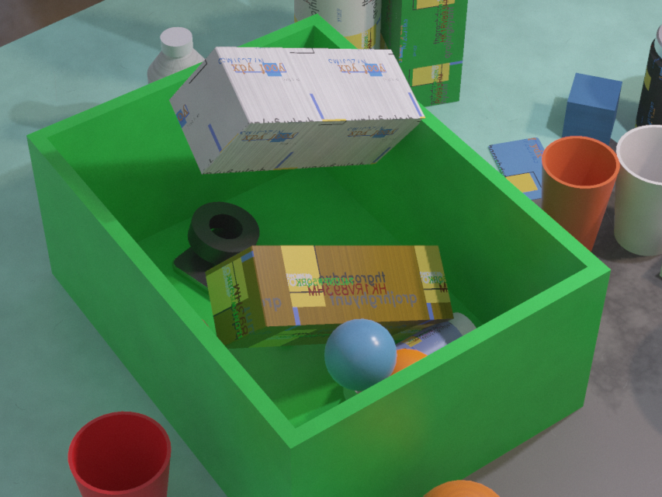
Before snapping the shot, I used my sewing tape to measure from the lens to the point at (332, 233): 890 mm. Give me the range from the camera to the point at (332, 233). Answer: 890 mm
